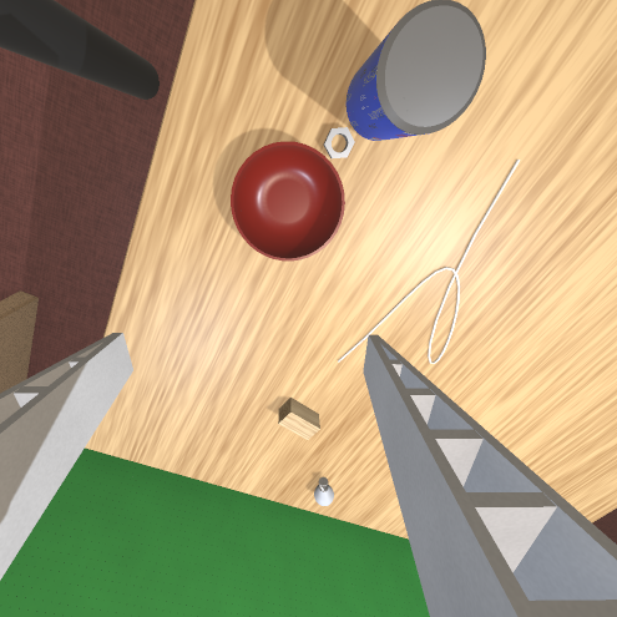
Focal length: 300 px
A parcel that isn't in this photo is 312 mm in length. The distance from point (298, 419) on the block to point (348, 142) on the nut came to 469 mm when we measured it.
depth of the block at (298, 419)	578 mm
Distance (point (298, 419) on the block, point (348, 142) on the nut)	469 mm
